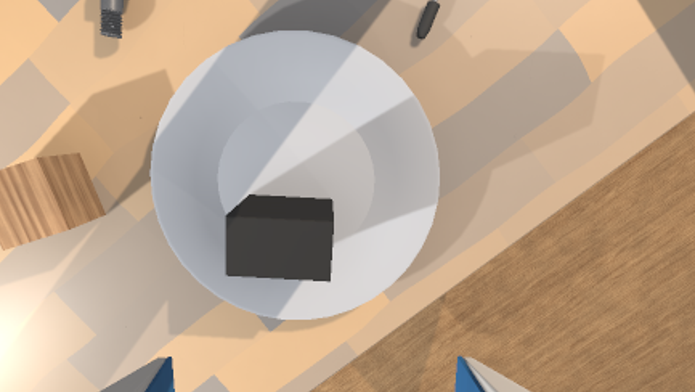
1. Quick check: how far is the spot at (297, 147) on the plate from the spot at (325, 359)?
Roughly 7.7 inches
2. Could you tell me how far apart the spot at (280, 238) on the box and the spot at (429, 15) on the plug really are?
Roughly 7.9 inches
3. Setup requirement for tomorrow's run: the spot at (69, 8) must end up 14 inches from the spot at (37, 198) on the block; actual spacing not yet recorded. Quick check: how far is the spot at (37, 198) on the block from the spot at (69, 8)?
Roughly 5.9 inches
